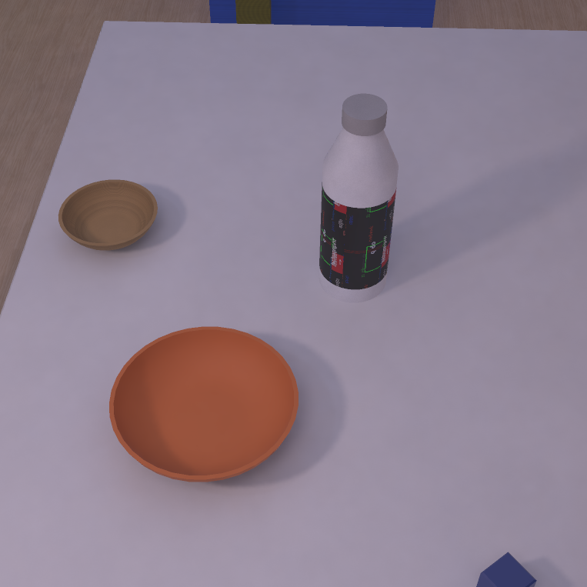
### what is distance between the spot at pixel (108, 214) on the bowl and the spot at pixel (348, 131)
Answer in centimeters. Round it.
Approx. 26 centimetres

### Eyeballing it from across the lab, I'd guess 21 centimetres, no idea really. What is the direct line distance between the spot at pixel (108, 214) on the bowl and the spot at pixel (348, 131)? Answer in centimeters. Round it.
Approx. 26 centimetres

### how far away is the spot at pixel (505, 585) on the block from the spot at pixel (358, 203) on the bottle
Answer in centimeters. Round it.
Approx. 27 centimetres

